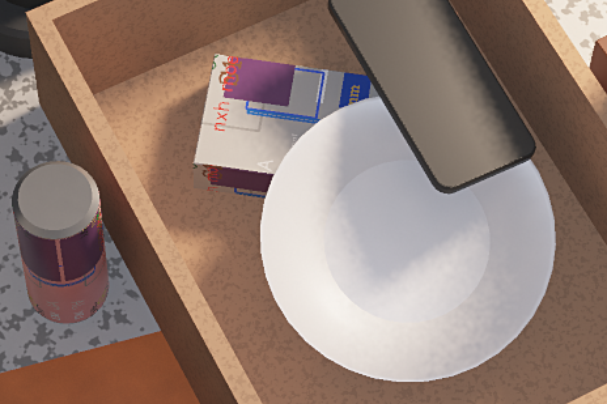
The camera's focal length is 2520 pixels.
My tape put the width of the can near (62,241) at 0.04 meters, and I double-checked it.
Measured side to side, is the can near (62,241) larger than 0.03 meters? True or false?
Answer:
true
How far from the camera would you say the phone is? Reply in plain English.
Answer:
The depth is 1.26 meters.
